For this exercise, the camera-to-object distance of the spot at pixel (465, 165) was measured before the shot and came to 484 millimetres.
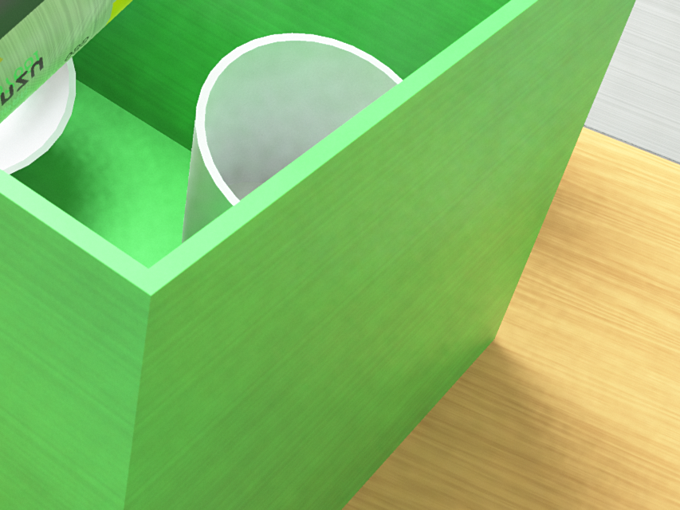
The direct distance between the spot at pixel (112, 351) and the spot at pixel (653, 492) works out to 438 millimetres.
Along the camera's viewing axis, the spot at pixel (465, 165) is 484 millimetres out.
